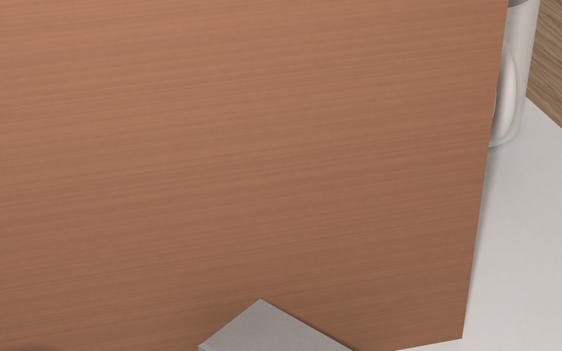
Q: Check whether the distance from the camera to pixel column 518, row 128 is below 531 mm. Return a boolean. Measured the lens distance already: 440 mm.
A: True
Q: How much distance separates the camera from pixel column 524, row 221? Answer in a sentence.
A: That's 390 mm.
